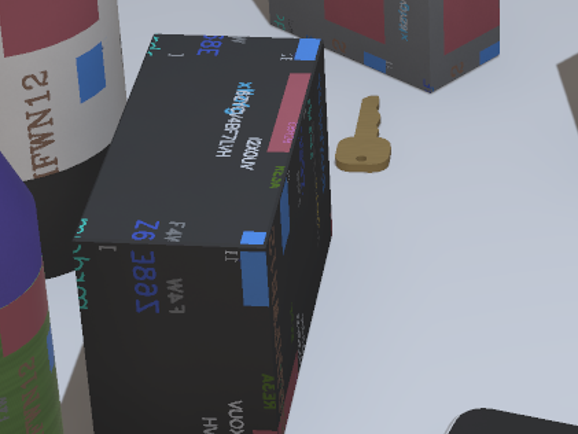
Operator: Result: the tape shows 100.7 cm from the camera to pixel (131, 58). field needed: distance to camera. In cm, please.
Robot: The camera is 100.7 cm from pixel (131, 58).
